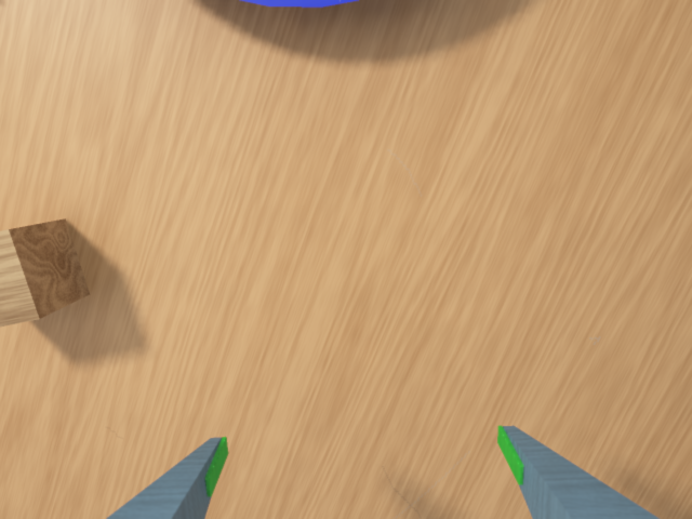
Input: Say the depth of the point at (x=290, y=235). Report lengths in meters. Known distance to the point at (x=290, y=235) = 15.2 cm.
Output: 0.152 m
